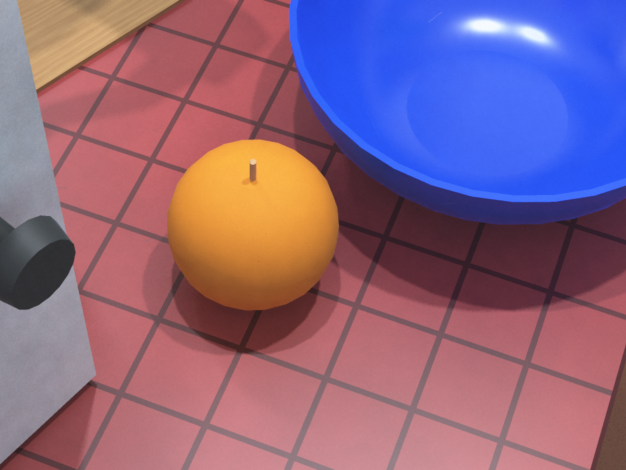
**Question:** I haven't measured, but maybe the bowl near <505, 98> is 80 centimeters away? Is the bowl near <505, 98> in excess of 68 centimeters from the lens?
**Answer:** Nope

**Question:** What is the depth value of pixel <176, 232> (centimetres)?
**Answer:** 50 centimeters

